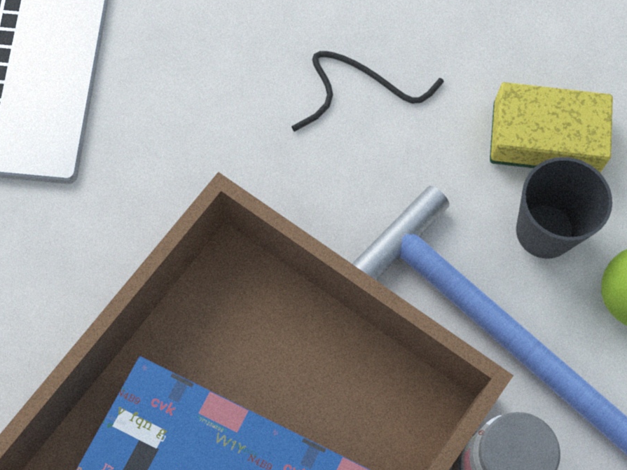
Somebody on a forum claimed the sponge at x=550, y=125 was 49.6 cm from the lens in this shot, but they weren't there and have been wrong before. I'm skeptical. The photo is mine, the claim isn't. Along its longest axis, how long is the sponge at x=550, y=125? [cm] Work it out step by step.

Distance ≈ 95.5 cm
Edge pixels: (492, 122), (611, 135)
Span in pixels = √((611 − 492)² + (135 − 122)²) = 120 px
Focal length ≈ 1050 px
Physical span = distance × span in pixels / focal length = 95.5 × 120 / 1050 = 10.9 cm
